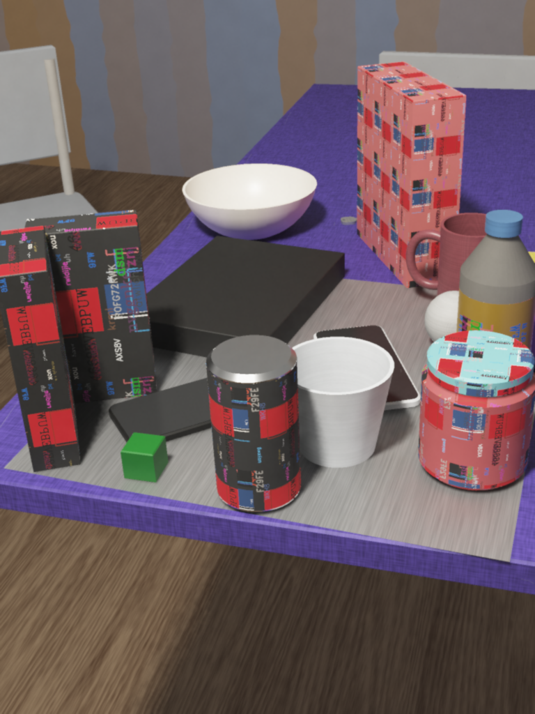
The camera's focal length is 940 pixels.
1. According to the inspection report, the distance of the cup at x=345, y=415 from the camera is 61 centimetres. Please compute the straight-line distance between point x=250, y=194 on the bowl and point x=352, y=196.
12.3 centimetres
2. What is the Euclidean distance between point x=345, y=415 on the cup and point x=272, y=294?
23.4 centimetres
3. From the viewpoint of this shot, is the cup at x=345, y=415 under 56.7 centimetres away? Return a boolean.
False
